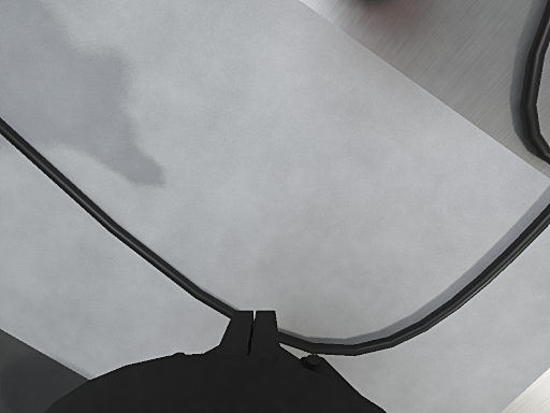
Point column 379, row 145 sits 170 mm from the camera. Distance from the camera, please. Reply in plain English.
No need to estimate: it's 170 mm.
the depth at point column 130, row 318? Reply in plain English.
Depth: 208 mm.
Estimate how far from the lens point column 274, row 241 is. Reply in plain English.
187 mm from the camera.
